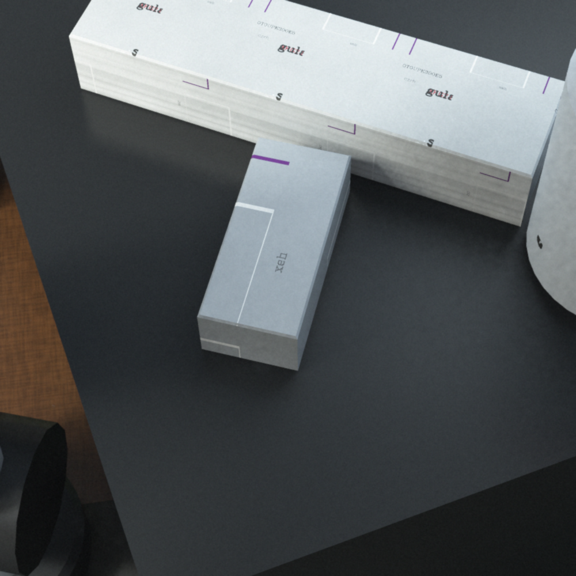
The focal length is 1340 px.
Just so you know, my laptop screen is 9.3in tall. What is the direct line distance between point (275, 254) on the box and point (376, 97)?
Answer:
3in
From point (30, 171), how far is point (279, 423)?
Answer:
6in
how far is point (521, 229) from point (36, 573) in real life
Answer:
12.7in
